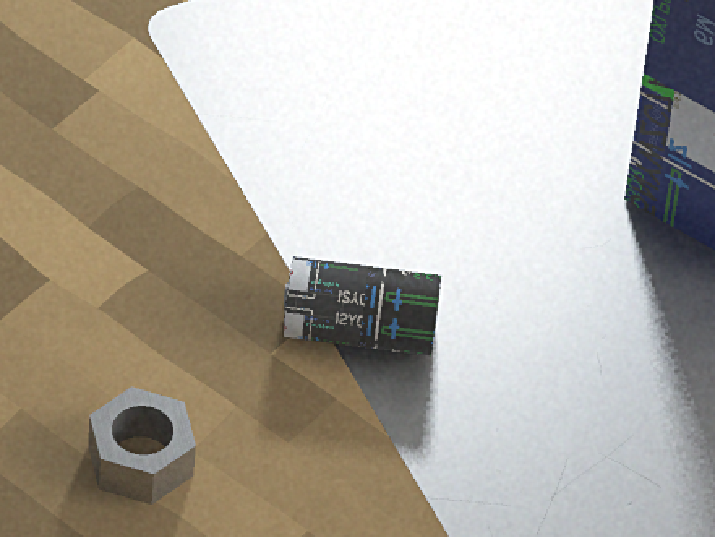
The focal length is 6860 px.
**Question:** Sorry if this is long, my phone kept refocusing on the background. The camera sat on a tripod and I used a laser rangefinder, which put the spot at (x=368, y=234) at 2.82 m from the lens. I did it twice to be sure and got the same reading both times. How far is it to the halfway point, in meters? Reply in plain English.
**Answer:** That would be 1.41 m.

